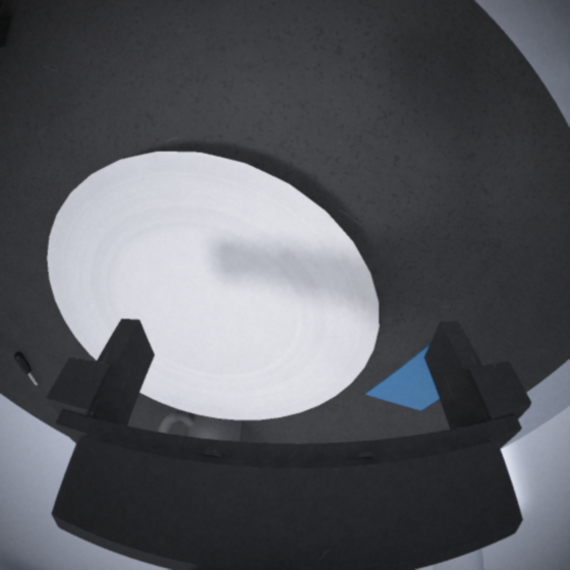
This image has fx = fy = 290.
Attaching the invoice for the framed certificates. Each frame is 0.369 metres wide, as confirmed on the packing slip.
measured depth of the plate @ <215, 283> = 0.18 metres
